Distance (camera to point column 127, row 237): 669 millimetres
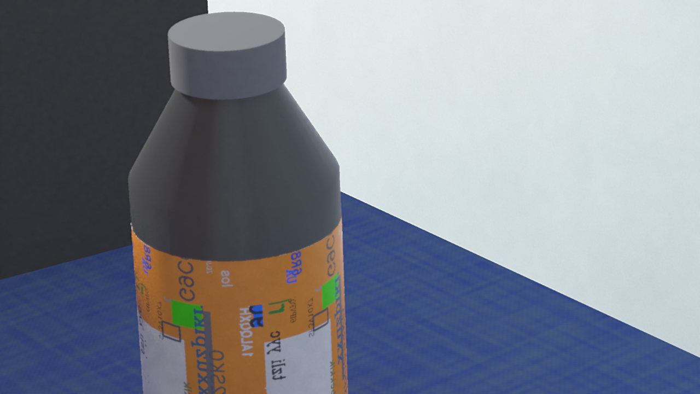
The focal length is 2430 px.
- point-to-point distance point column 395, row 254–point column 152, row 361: 143 millimetres
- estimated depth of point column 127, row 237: 669 millimetres
